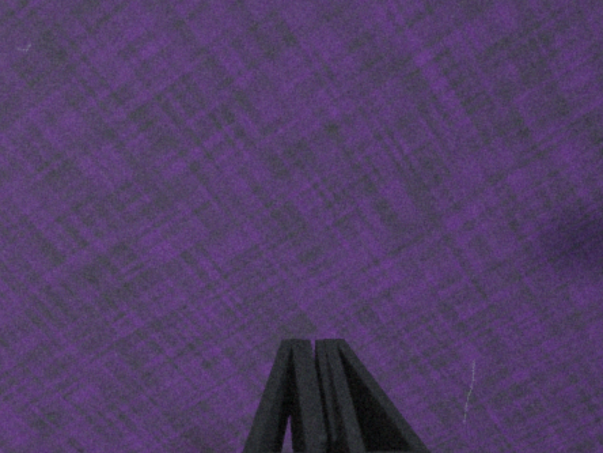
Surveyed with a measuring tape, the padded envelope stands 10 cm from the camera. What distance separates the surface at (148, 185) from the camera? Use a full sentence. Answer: The camera is separated from the surface at (148, 185) by 13.6 cm.
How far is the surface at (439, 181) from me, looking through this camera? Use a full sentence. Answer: The range from the camera to the surface at (439, 181) is 13.9 cm.
